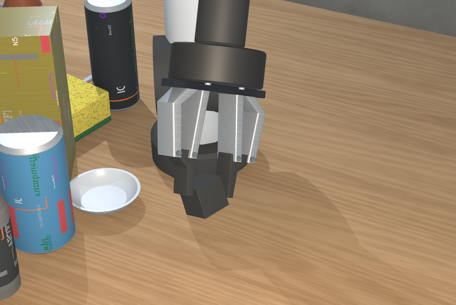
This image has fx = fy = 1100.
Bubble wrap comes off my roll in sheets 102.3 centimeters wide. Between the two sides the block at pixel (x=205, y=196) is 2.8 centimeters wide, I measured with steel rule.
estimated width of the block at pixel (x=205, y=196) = 2.8 centimeters.
